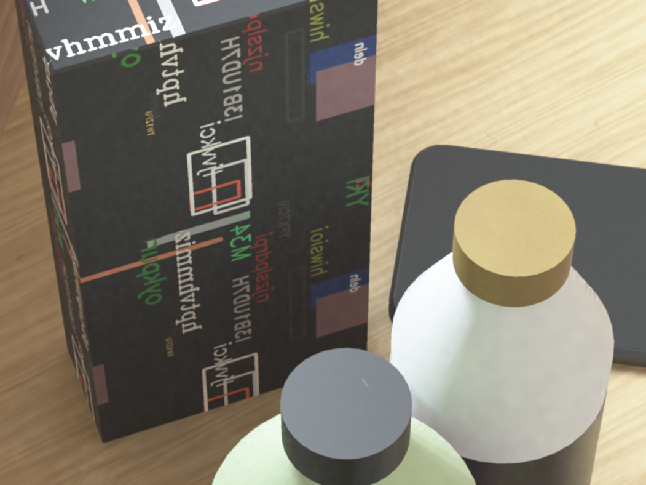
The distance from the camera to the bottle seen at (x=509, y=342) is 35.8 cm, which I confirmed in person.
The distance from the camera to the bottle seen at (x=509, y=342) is 35.8 cm.
